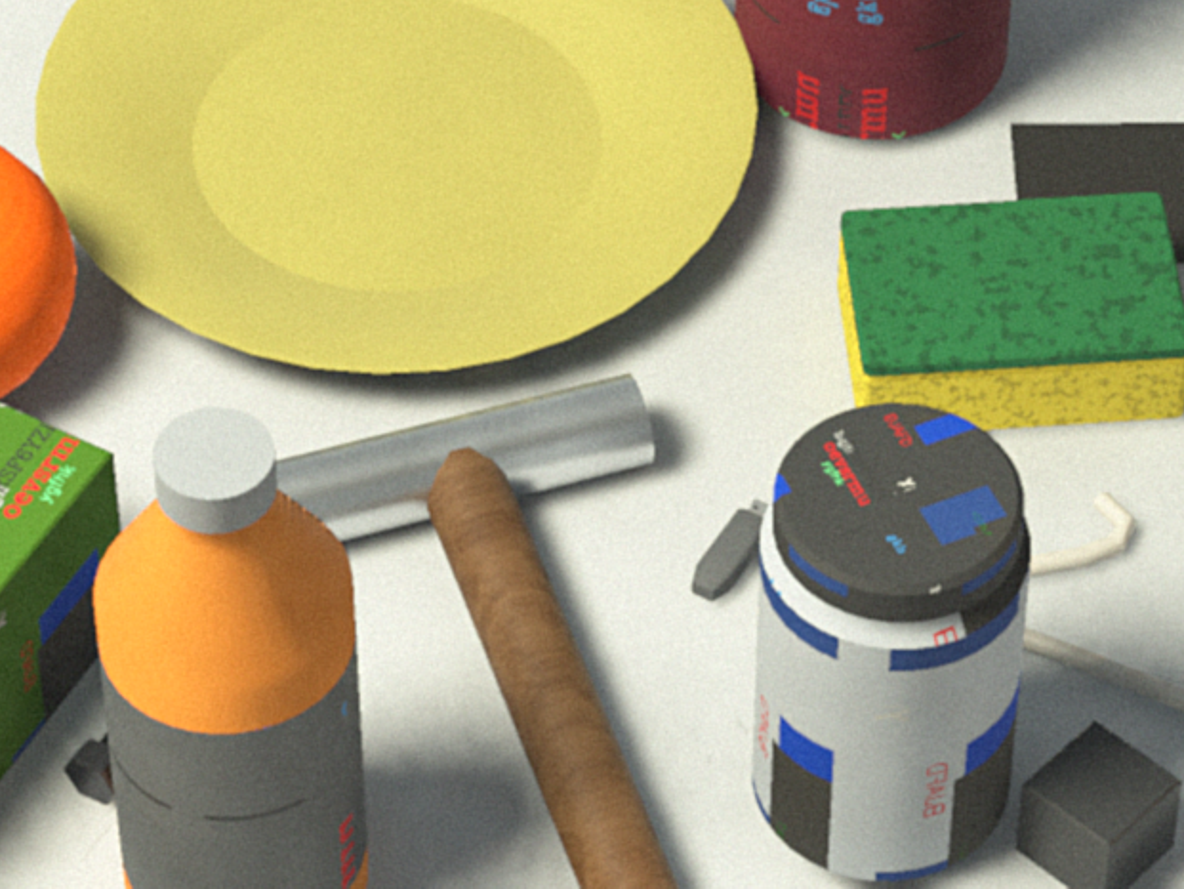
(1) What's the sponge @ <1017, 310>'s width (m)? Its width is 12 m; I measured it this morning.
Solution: I think there's been a mix-up: it looks like 0.07 m, not 12 m.
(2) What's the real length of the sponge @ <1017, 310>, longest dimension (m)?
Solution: 0.1 m
